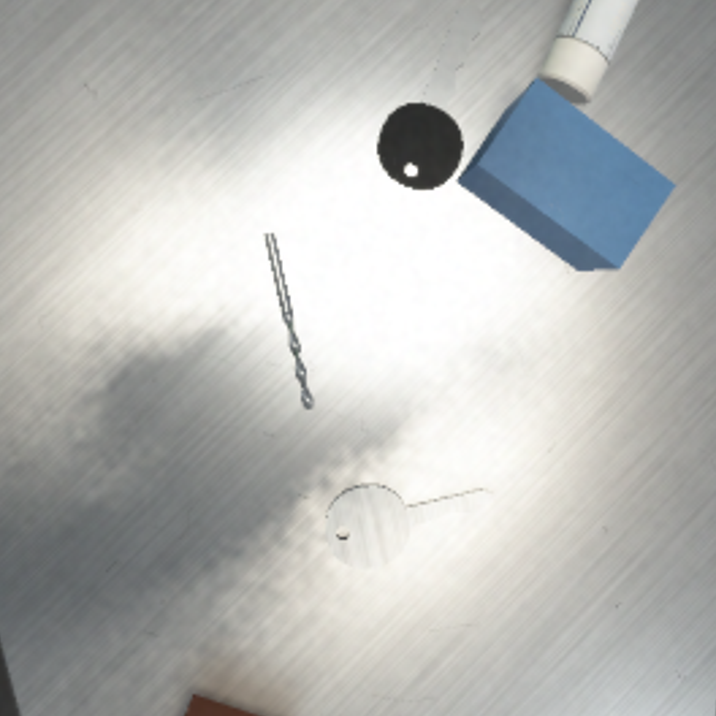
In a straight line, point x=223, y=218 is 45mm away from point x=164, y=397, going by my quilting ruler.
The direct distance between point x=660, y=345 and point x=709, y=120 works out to 60mm.
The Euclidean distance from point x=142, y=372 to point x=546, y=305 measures 100mm.
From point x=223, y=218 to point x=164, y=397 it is 45mm.
